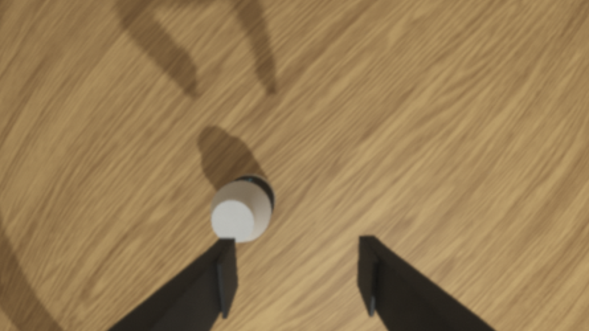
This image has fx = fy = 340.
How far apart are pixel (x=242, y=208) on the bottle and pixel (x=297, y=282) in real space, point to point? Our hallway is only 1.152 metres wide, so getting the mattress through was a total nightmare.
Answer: Approximately 0.142 metres.
